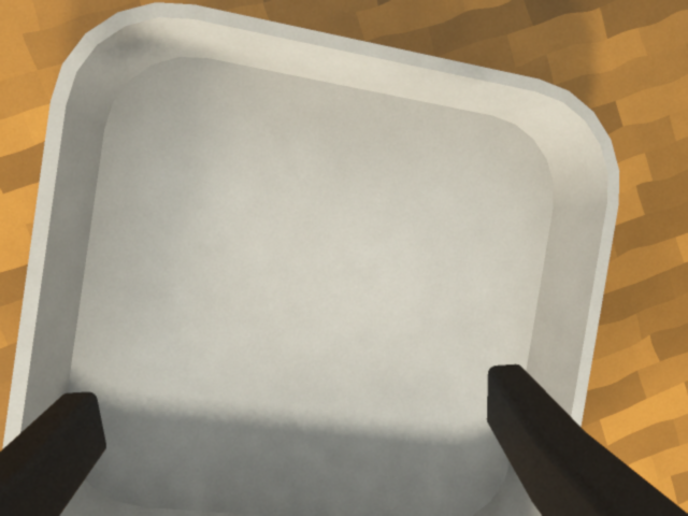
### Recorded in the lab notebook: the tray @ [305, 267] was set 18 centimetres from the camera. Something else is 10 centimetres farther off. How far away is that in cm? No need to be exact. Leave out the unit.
28

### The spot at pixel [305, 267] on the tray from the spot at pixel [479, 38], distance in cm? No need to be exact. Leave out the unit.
11

